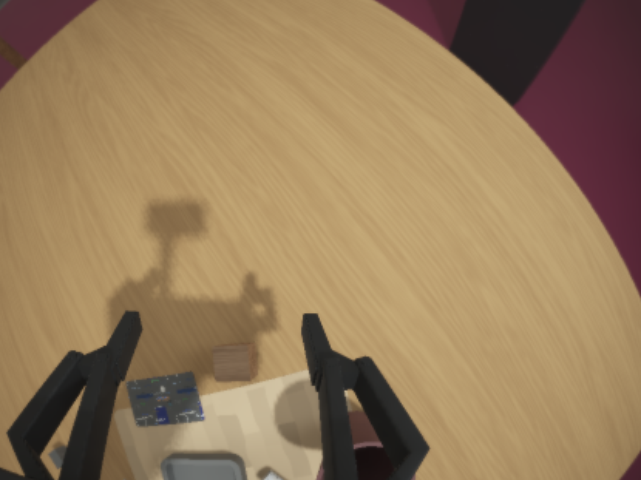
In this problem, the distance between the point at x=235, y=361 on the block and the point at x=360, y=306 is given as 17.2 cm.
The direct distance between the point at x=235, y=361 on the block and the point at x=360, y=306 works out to 17.2 cm.
